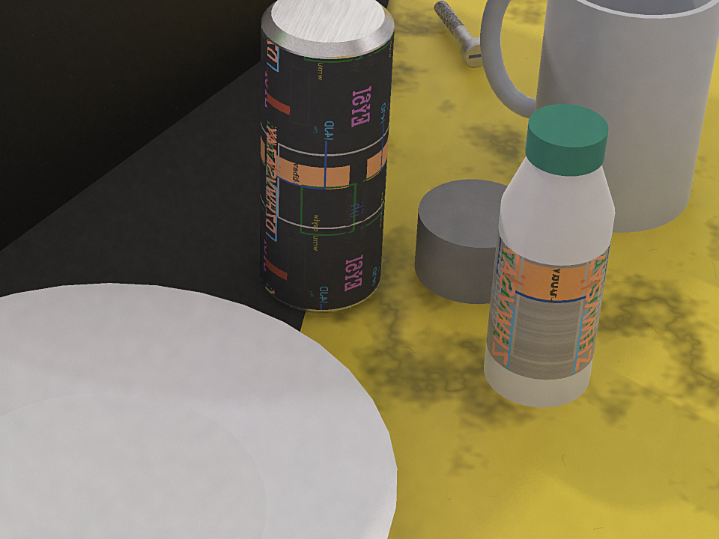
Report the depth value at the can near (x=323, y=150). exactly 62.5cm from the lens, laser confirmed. 62.5cm
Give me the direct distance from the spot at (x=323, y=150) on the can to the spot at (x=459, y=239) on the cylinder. 7.5cm
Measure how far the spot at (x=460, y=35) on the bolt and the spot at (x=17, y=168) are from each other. 23.8cm
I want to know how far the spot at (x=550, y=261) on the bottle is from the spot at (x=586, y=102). 11.6cm
